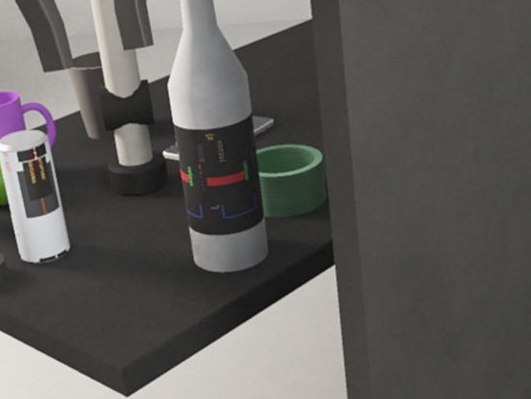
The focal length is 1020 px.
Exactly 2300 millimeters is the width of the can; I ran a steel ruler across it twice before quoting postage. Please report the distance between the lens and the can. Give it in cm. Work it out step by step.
2300 millimeters can't be right, so I'll go by the picture.
True size ≈ 5.1 cm
Opposite edges: (9, 202), (58, 192)
Apparent size = √((58 − 9)² + (202 − 192)²) = 50 px
Distance from the camera = focal length × true size ÷ apparent size = 1020 × 5.1 ÷ 50 = 104.0 cm
